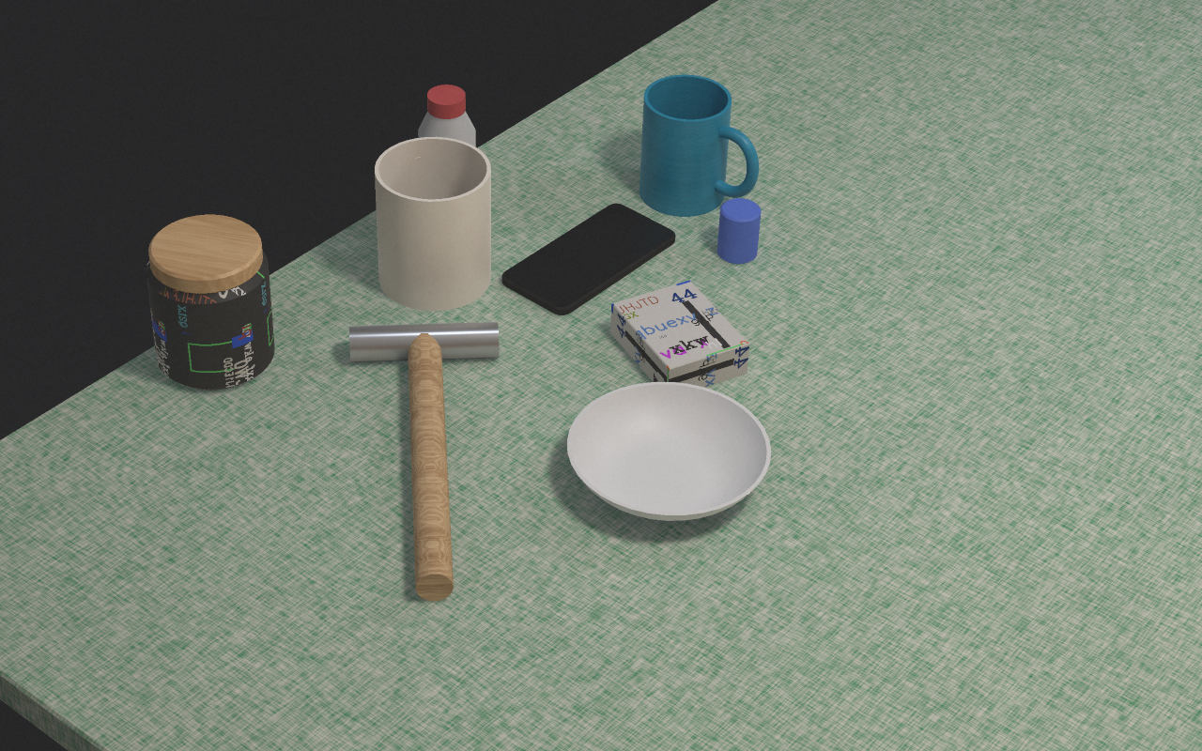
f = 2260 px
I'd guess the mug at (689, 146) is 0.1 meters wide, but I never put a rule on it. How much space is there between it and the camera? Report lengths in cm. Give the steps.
Real size ≈ 9.2 cm
Endpoints: (641, 145), (753, 145)
Apparent size = 753 − 641 = 112 px
Distance = focal length × real size ÷ apparent size = 2260 × 9.2 ÷ 112 = 185.6 cm
